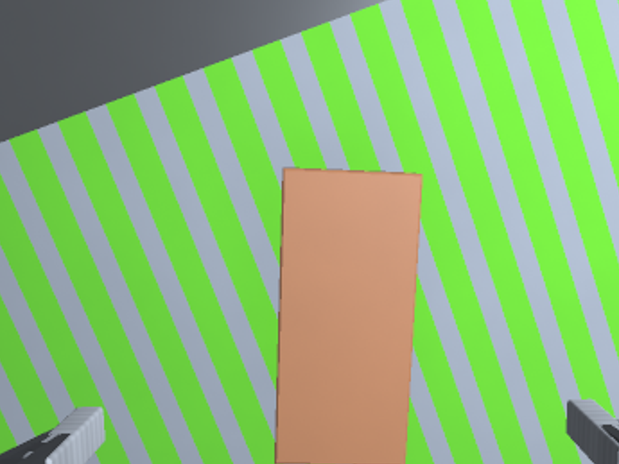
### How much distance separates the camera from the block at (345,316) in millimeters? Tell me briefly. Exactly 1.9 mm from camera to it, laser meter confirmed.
1.9 mm can't be right. It looks like about 218 mm.

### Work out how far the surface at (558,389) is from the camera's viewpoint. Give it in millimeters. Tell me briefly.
It's roughly 287 mm from the lens.

